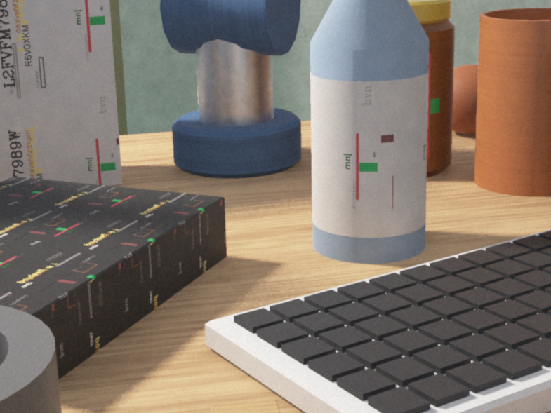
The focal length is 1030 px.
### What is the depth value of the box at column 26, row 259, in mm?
~481 mm

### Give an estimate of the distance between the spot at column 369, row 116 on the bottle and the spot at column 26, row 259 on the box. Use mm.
~192 mm

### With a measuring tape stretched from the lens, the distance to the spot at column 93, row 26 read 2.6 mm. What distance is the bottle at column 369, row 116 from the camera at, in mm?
~545 mm

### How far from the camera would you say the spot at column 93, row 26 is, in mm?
2.6 mm can't be right. It looks like about 699 mm.

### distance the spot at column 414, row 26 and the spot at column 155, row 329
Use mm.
~209 mm

